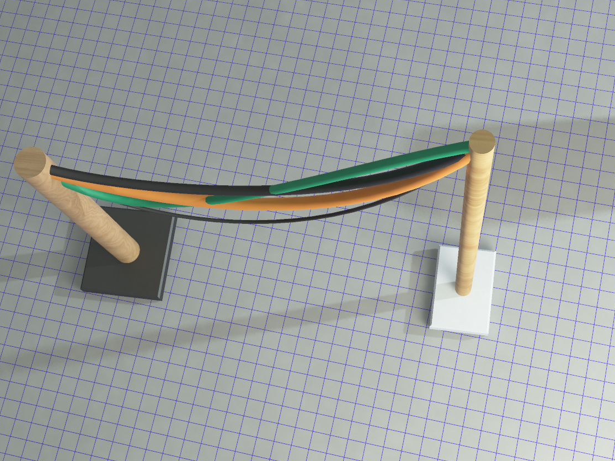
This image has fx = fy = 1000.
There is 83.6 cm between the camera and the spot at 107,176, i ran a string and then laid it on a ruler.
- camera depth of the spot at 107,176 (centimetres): 83.6
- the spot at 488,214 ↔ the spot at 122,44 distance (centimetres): 46.8
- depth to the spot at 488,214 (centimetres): 106.1
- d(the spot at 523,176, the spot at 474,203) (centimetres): 35.5
